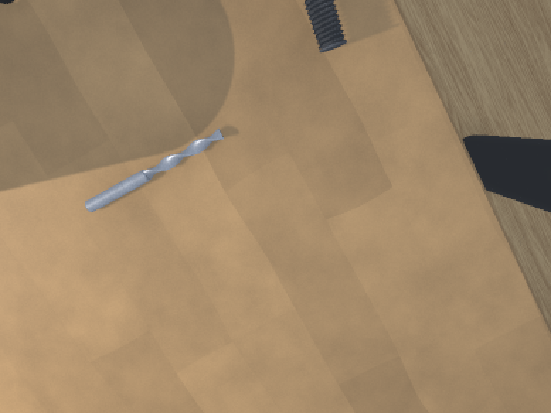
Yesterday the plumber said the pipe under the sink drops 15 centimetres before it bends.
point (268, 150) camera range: 32.3 centimetres
